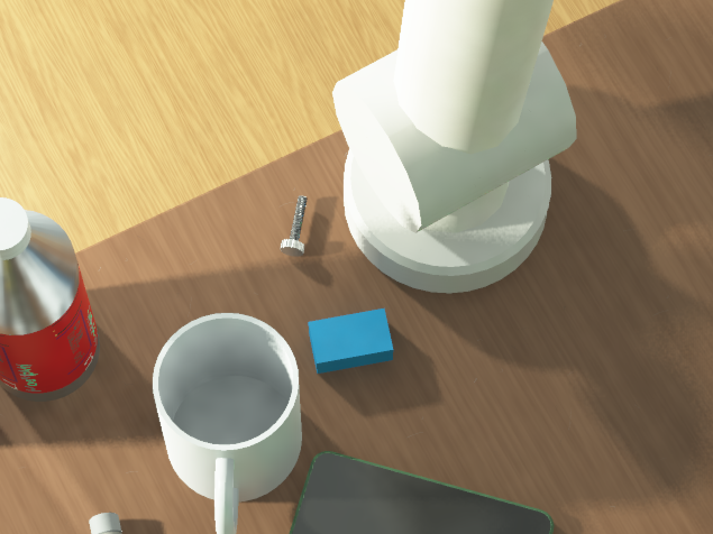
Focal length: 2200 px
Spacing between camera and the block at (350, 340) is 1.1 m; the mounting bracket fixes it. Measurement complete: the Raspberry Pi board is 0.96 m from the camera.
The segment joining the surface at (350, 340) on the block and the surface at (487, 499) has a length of 0.1 m.
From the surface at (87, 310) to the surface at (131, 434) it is 0.08 m.
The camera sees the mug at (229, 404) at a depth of 1.1 m.
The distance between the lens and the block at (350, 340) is 1.1 m.
